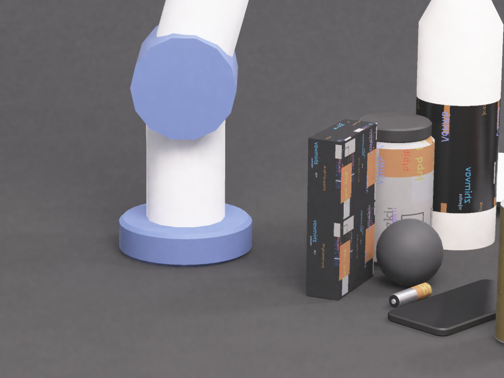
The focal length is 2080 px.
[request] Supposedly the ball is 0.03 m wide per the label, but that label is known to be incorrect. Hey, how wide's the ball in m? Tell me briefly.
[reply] roughly 0.07 m
